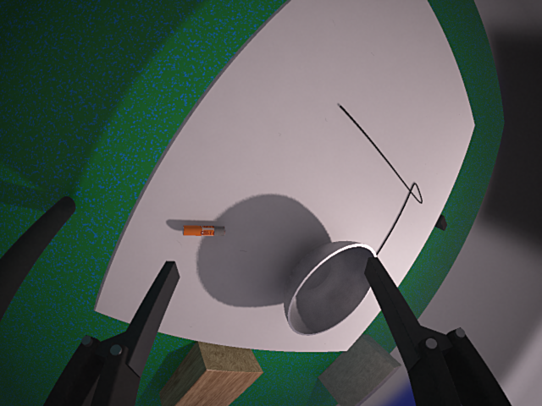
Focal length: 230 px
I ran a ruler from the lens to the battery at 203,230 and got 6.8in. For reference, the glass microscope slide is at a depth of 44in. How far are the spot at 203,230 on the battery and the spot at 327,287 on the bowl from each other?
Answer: It comes to 6.7in.
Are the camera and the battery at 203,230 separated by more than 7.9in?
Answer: nope
